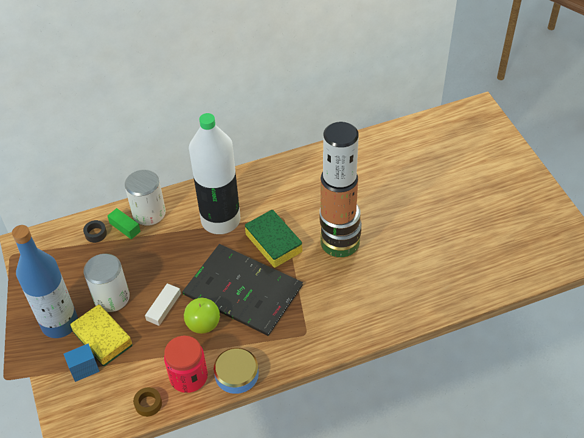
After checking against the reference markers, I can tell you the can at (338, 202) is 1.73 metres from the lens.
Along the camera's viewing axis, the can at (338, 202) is 1.73 metres out.
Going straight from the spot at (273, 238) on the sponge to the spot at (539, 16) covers 2.21 metres.
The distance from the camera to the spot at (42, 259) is 1.61 metres.
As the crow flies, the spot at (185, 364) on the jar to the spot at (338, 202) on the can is 0.43 metres.
